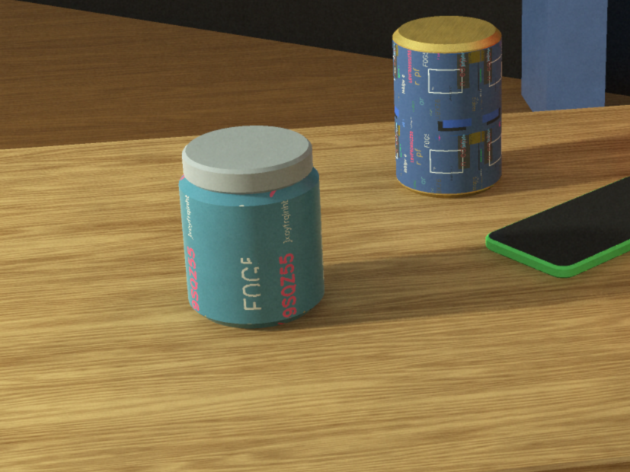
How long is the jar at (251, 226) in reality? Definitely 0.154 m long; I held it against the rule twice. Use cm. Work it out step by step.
Actual size = 15.4 cm (your figure)
So the length is 15.4 cm.
